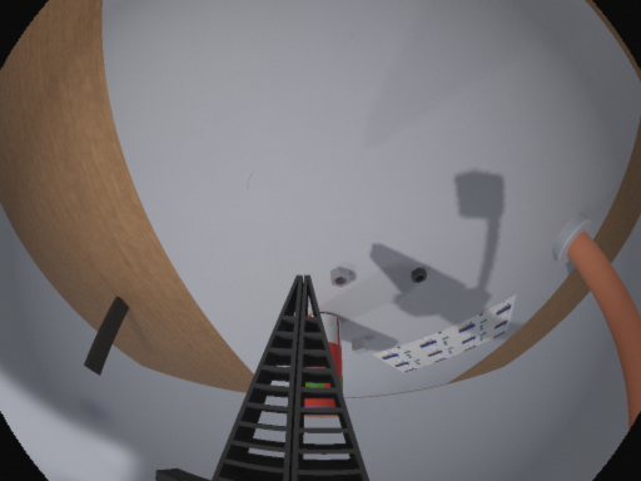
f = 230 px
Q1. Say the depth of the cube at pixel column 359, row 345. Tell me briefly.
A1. Roughly 33.1 centimeters from the viewpoint.

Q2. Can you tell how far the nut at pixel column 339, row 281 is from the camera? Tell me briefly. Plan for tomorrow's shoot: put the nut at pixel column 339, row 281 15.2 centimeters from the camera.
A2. 23.7 centimeters, roughly.

